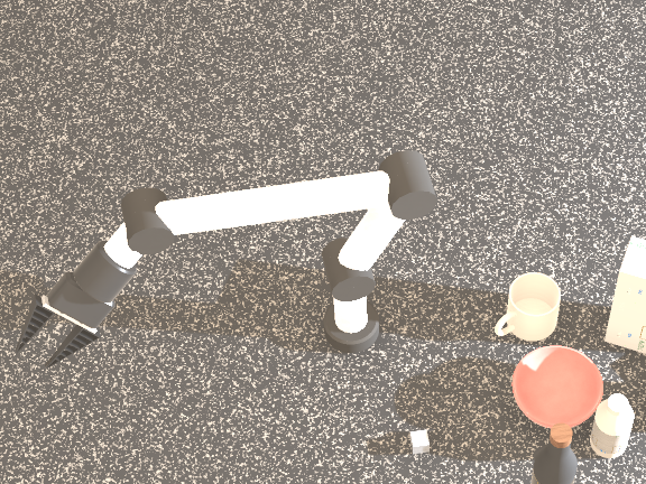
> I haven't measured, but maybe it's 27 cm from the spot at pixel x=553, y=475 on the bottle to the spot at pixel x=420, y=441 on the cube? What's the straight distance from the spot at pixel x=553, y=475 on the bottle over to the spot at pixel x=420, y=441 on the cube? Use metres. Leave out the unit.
0.25
